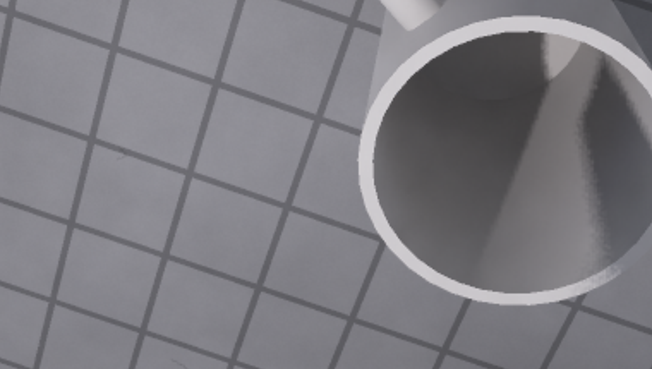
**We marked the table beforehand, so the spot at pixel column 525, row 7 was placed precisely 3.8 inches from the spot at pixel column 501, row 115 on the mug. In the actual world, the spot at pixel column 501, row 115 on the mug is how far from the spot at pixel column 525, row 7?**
3.8 inches

